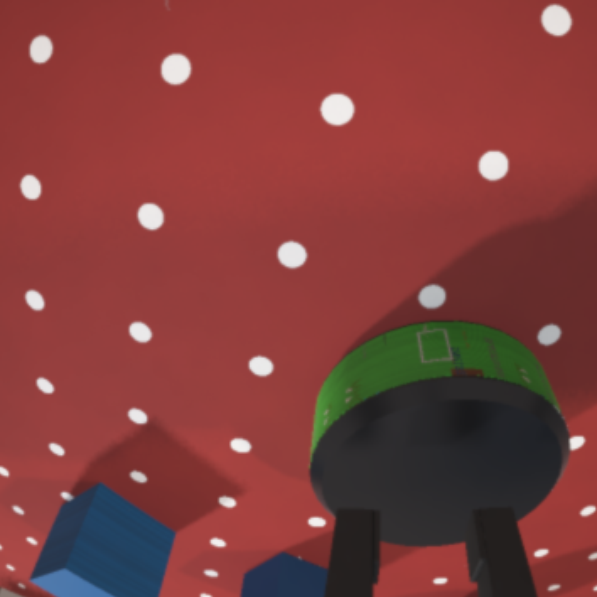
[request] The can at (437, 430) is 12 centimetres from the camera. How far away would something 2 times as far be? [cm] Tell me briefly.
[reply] Going by the figure you gave, it's 24 centimetres.
